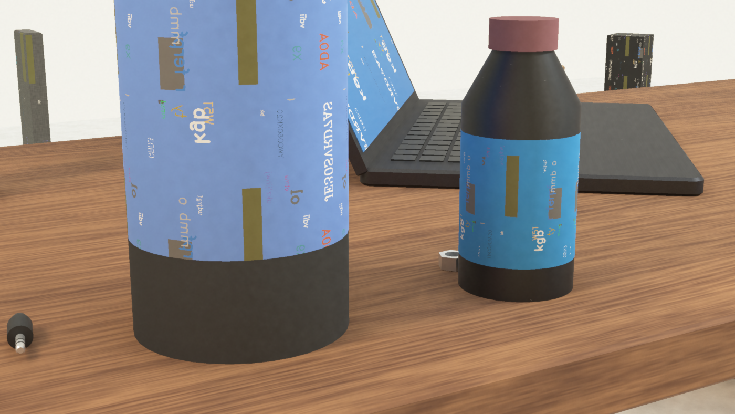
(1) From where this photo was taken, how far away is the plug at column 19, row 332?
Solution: roughly 0.404 m
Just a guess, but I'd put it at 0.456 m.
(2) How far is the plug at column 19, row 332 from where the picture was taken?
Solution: roughly 0.404 m
